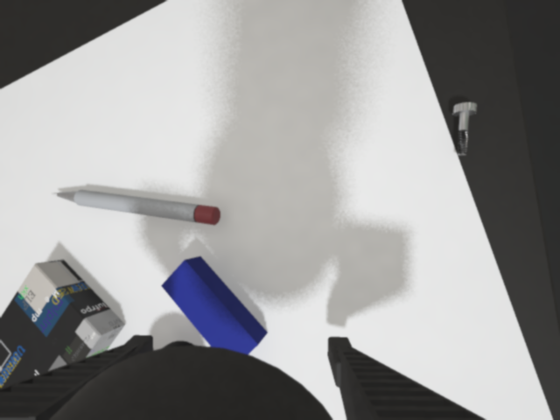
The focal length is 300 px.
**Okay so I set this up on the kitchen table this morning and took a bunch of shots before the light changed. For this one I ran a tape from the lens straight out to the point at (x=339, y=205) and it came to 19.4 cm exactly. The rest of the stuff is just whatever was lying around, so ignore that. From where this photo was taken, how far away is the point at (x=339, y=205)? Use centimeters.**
19.4

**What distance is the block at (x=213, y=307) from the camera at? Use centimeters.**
19

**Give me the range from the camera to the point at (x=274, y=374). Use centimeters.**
7.9

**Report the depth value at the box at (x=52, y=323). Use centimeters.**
21.7

